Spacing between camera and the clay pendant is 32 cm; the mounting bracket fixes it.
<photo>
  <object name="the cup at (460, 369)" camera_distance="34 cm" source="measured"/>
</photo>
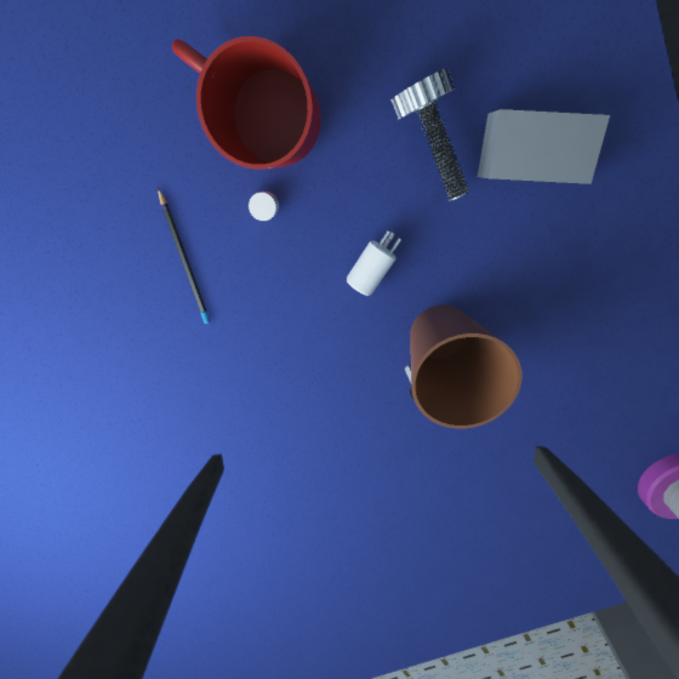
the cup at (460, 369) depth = 34 cm
